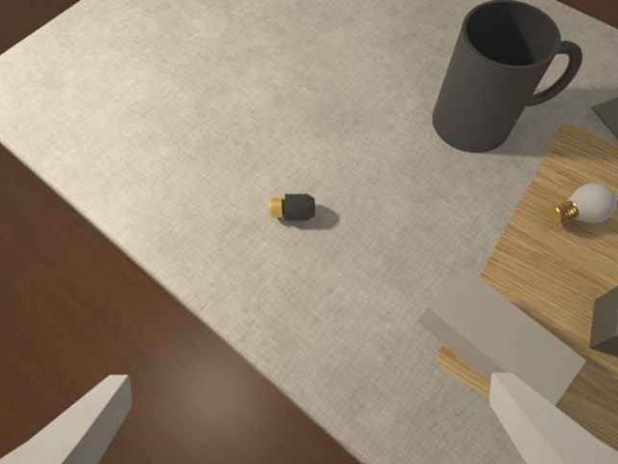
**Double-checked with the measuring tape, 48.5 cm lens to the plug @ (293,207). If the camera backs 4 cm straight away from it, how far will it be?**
52.5 cm

